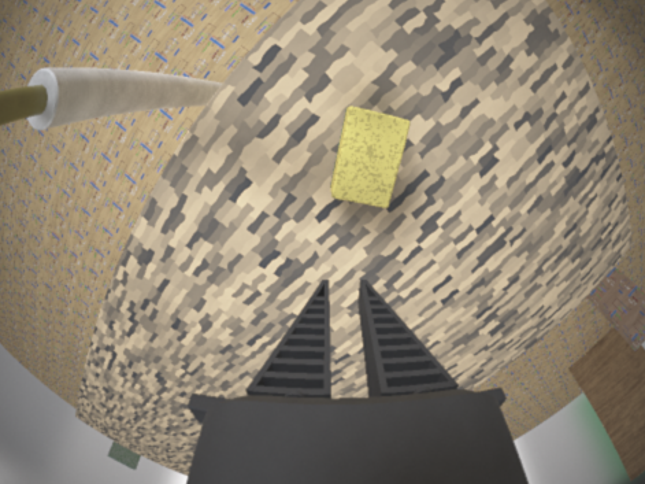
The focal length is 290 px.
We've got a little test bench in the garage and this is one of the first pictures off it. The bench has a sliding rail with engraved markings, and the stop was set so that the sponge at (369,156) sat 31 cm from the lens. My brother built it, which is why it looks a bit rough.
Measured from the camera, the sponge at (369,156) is 31 cm away.
